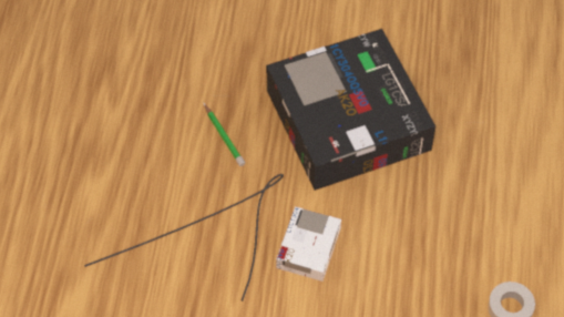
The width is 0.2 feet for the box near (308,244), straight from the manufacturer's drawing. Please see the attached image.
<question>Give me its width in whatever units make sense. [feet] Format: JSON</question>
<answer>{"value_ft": 0.2}</answer>
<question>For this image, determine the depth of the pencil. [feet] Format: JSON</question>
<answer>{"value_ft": 6.2}</answer>
